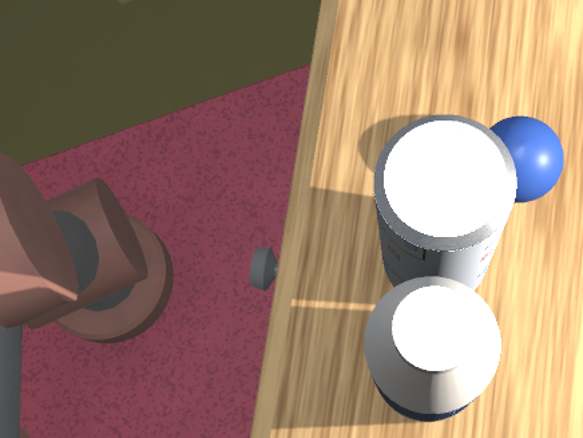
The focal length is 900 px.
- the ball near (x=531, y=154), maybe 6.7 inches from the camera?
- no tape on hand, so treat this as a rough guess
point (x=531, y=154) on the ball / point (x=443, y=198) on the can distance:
4.4 inches.
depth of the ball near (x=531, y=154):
16.8 inches.
